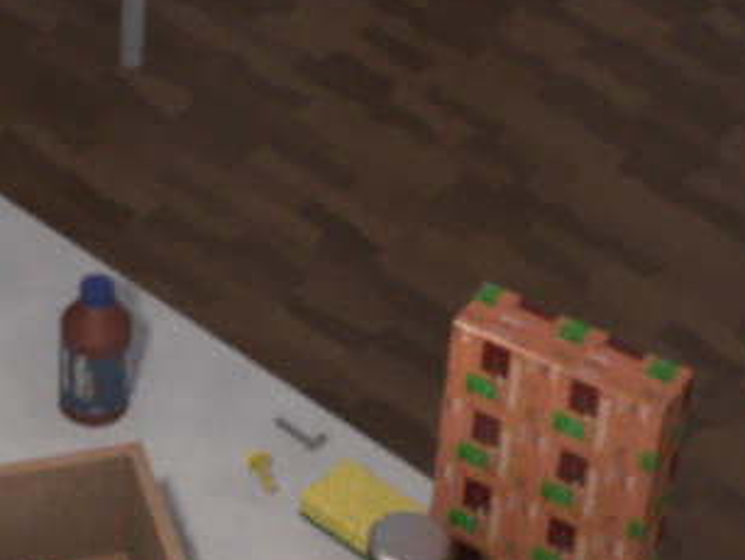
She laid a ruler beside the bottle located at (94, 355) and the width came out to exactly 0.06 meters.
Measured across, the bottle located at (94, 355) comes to 0.06 meters.
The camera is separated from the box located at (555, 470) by 2.87 meters.
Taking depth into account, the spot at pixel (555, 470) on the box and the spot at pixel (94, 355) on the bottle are 0.43 meters apart.
